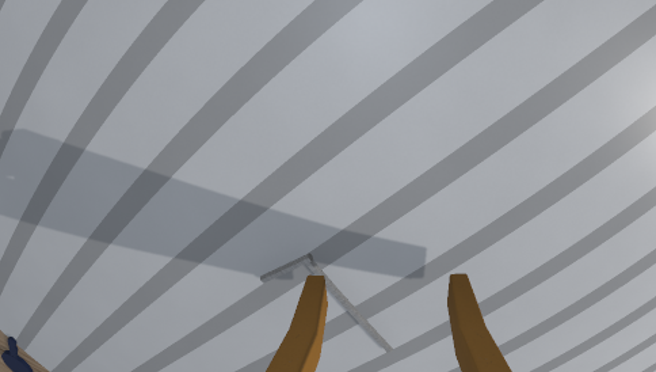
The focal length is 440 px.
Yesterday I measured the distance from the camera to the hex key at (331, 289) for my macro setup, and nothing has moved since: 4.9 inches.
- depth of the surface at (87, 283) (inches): 5.5
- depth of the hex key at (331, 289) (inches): 4.9
